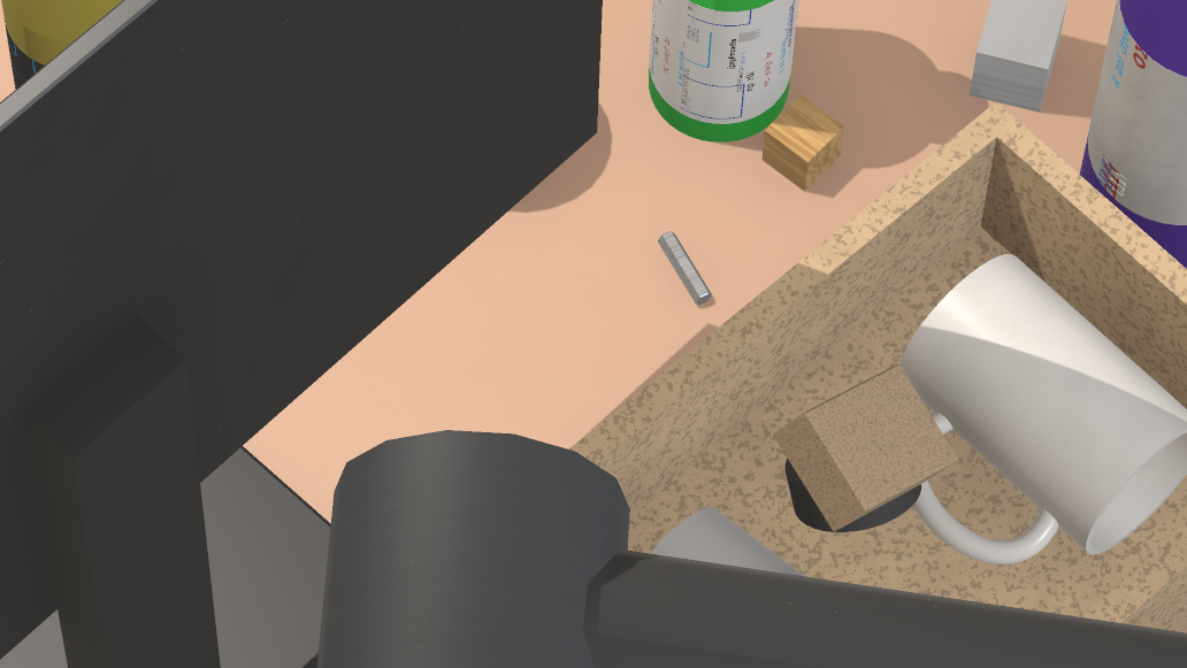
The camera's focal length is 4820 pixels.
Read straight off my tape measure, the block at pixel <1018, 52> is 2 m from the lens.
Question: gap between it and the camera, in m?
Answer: That's given as 2 m.

